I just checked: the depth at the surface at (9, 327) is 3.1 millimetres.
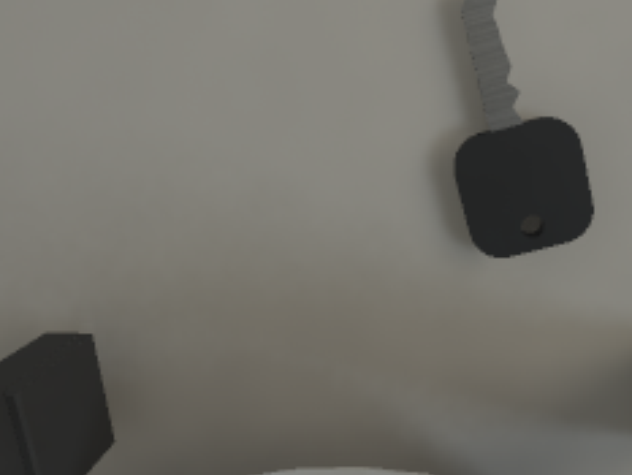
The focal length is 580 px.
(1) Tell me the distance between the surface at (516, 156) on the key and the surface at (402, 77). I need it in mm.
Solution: 23 millimetres
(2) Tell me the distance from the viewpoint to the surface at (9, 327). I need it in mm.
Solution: I think there's been a mix-up: it looks like 125 millimetres, not 3.1 millimetres.
